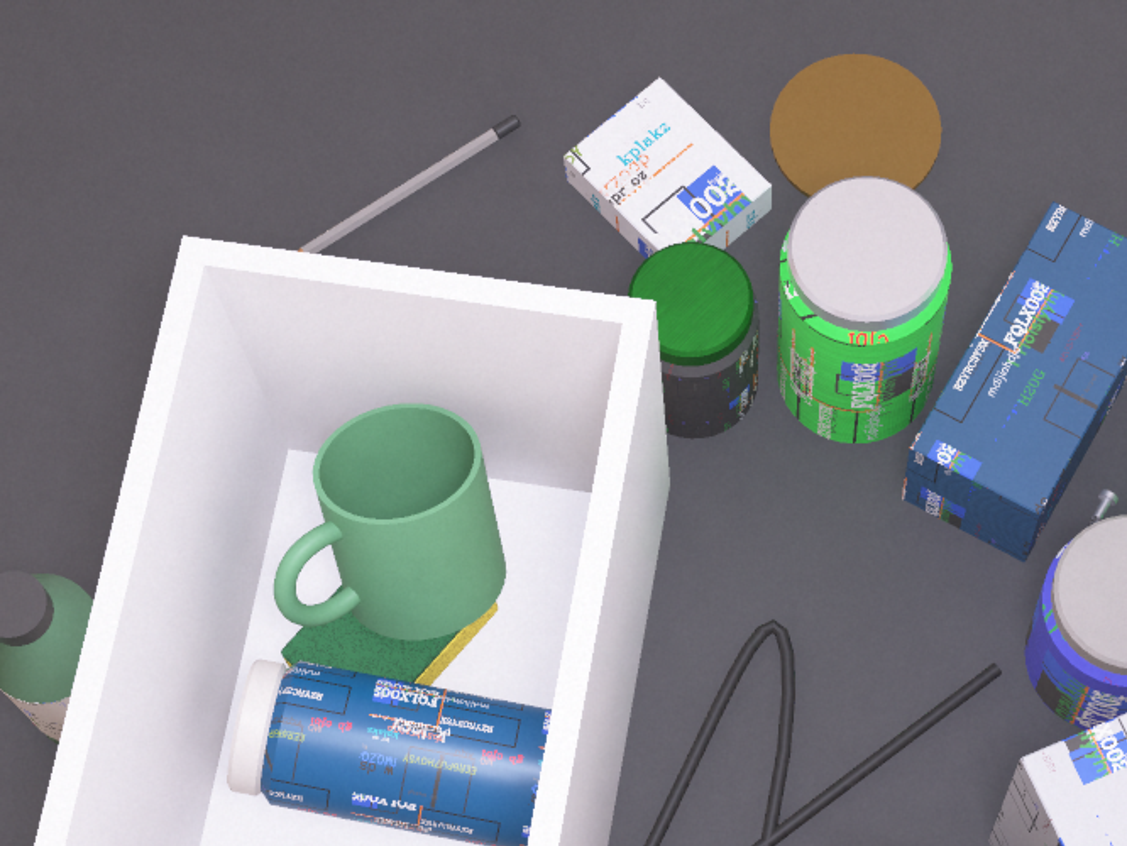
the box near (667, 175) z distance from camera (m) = 1.34
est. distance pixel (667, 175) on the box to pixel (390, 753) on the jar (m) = 0.34
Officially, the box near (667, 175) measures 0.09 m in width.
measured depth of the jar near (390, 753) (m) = 1.21
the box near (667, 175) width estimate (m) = 0.09
